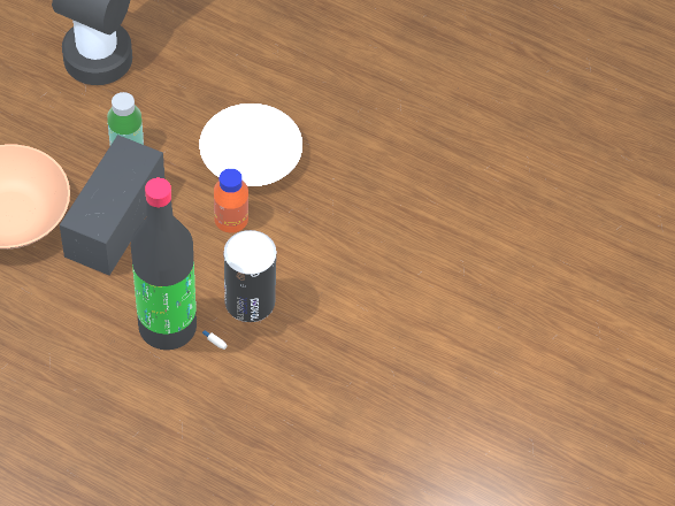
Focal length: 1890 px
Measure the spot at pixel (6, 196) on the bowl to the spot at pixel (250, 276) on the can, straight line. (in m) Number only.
0.4
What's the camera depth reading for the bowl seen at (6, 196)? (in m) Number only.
2.56
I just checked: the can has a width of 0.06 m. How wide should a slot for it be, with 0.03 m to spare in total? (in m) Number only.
0.09
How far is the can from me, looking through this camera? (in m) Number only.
2.23
